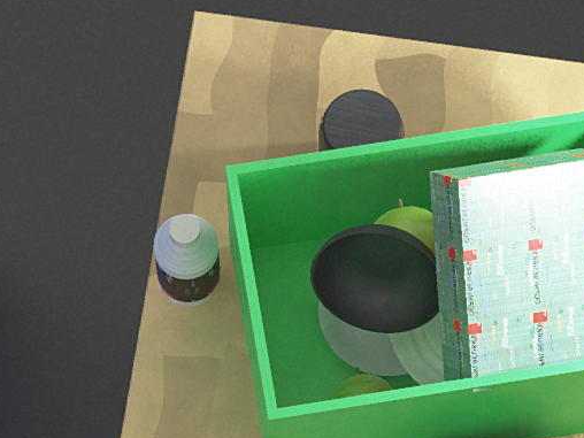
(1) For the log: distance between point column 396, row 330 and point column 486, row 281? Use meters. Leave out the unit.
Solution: 0.15
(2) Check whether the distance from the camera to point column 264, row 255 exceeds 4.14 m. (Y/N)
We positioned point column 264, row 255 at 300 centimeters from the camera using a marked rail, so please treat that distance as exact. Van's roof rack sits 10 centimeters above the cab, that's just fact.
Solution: N
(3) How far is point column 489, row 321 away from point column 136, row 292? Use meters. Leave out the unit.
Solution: 1.25
